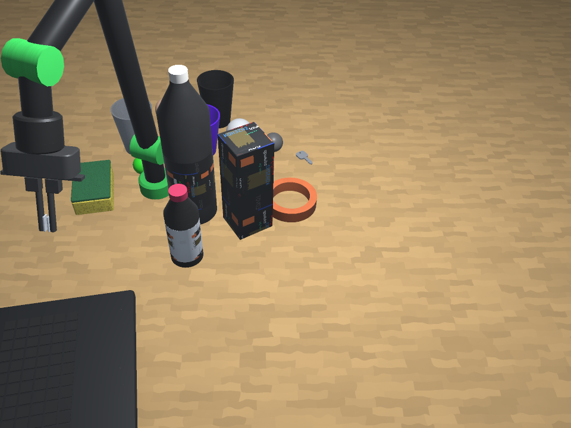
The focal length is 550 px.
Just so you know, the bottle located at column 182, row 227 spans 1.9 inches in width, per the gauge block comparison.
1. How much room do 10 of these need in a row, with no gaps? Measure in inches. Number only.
19
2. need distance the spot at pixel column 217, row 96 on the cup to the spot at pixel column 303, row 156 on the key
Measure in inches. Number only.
7.6
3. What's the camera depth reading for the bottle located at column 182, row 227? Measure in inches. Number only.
30.4
